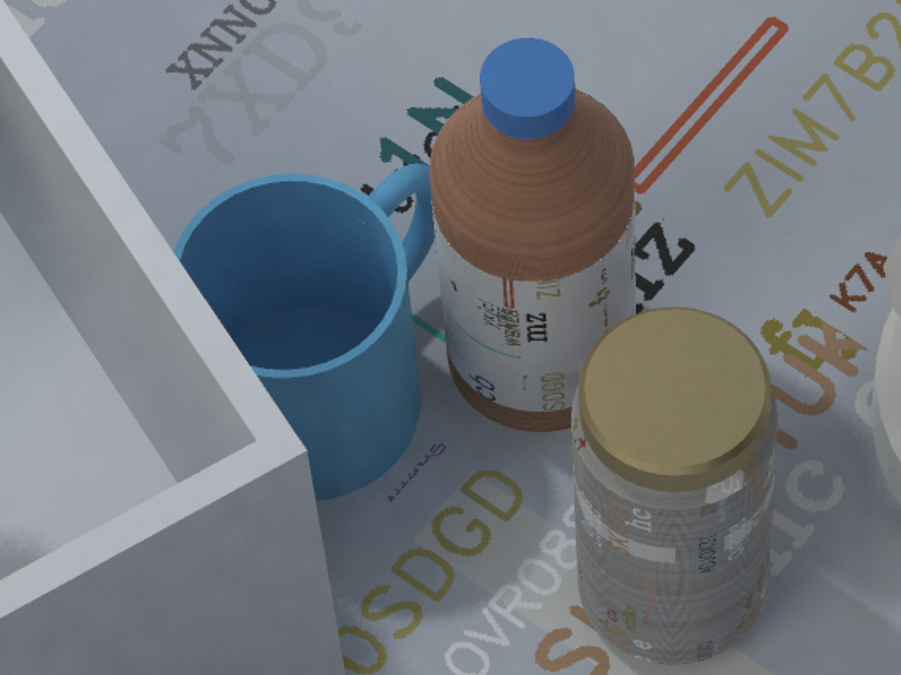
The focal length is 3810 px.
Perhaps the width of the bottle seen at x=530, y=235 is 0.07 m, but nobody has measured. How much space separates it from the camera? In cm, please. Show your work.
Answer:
True size ≈ 6.6 cm
Edge pixels: (435, 237), (634, 232)
Size in pixels = √((634 - 435)² + (237 - 232)²) = 199 px
Depth = focal length × true size / size in pixels = 3810 × 6.6 / 199 = 126.4 cm
